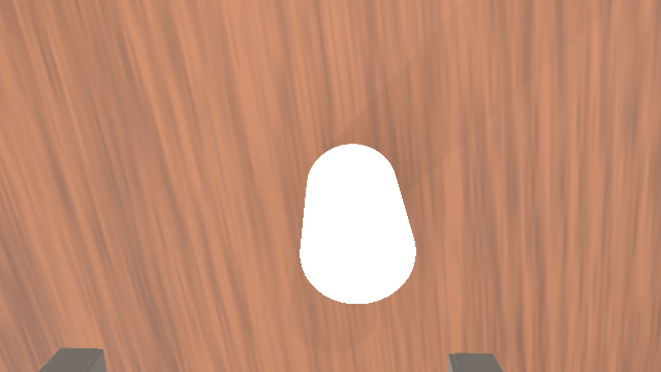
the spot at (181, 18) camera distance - 7.7 inches.
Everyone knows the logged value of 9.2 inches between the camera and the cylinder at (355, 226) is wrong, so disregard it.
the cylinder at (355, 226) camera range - 6.6 inches.
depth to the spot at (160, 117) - 8.2 inches.
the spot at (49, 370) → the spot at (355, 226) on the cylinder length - 3.3 inches.
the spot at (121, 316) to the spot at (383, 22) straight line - 6.1 inches.
